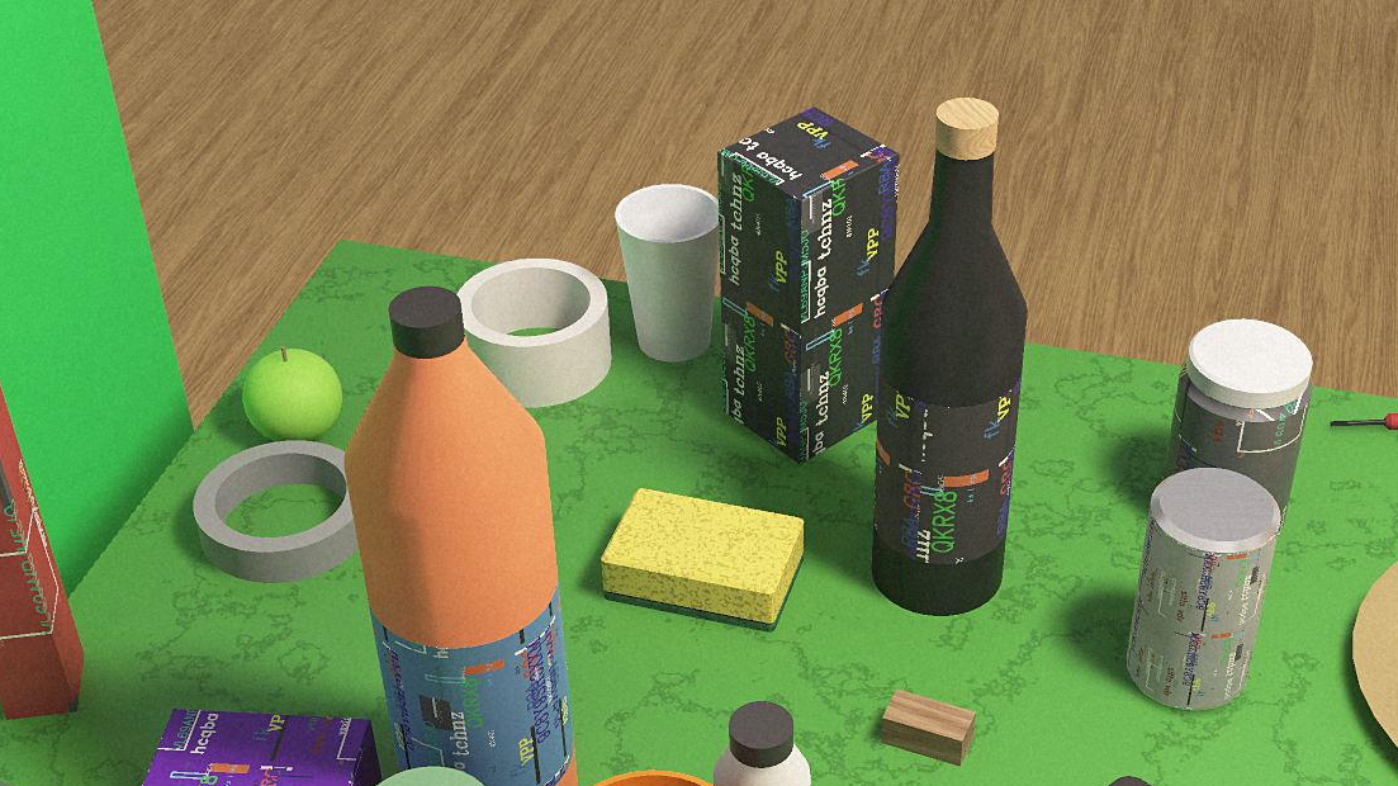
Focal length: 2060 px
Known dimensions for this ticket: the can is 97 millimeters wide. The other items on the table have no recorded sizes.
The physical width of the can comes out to 97 millimeters.
